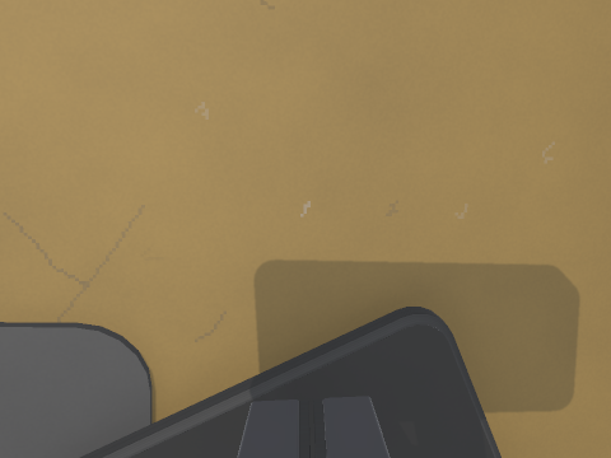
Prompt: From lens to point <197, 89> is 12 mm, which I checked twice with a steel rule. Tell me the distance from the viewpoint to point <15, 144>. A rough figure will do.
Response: approx. 12 cm

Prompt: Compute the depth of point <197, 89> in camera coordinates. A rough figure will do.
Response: It looks closer to 12 cm, so I'd double-check that 12 mm.

